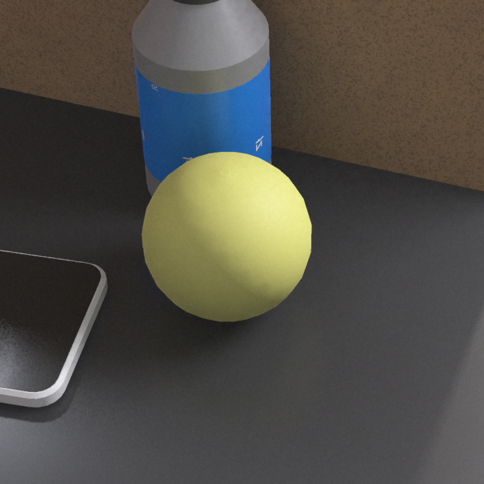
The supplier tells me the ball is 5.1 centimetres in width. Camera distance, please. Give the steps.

Real size = 5.1 cm (from the question)
Edges: (142, 236), (310, 236)
Apparent size = 310 - 142 = 168 px
Focal length ~ 1370 px
Depth = focal length * real size / apparent size = 1370 * 5.1 / 168 = 41.6 cm
